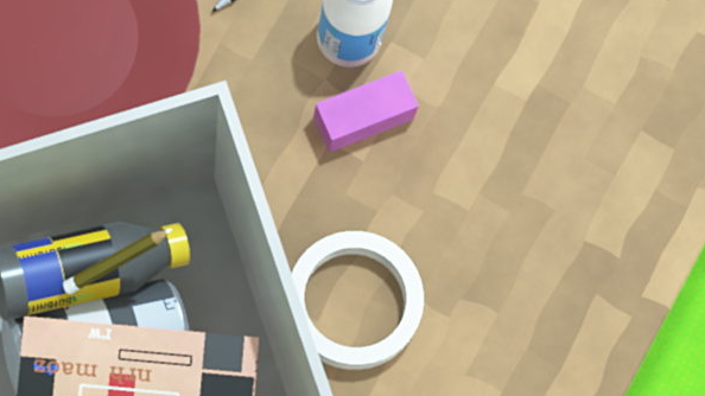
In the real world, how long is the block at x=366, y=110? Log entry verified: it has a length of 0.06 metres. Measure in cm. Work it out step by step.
Physical size = 6.0 cm (your figure)
There's nothing to calculate: the length is 6.0 cm.
